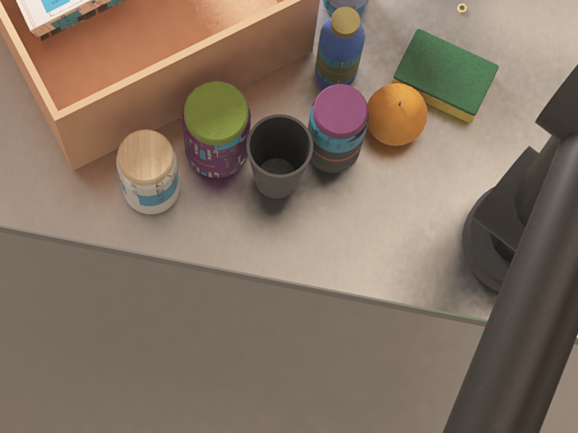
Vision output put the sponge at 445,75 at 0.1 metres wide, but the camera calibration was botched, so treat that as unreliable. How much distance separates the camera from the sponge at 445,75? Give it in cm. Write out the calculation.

Physical size ~ 9.9 cm
Opposite edges: (403, 56), (485, 94)
Size in pixels = sqrt((485 - 403)**2 + (94 - 56)**2) = 90 px
Focal length ~ 1460 px
Depth = focal length * physical size / size in pixels = 1460 * 9.9 / 90 = 160.6 cm
